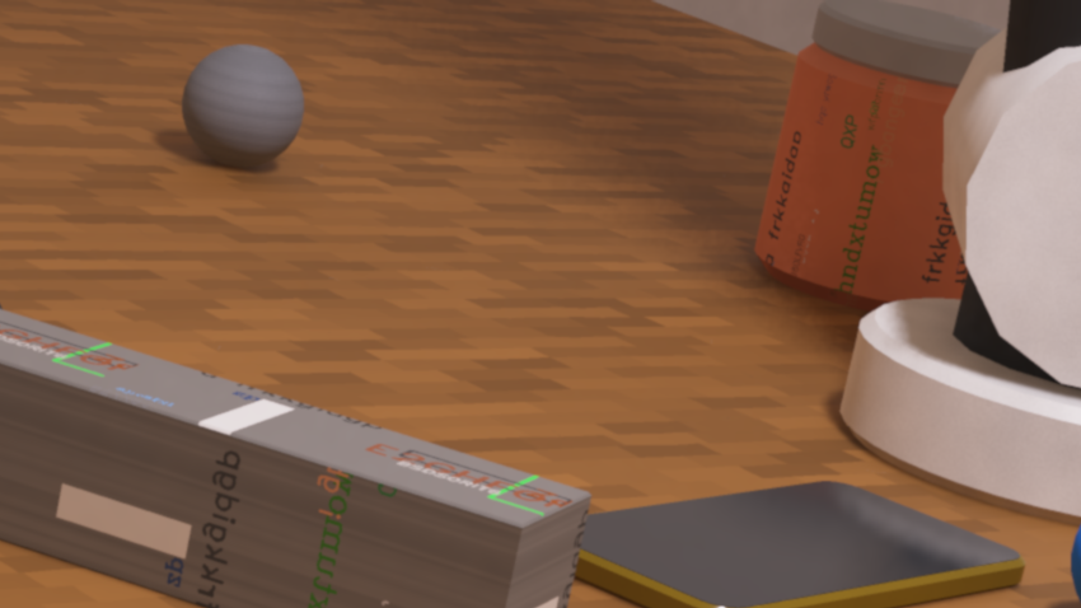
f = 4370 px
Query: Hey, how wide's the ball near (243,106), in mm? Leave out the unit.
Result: 42
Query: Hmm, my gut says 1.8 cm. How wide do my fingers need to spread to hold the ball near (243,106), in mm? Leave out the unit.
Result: 42
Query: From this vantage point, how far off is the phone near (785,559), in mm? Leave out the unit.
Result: 1160
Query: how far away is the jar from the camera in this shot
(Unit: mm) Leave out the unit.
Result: 1503
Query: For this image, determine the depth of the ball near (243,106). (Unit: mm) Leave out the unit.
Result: 1511
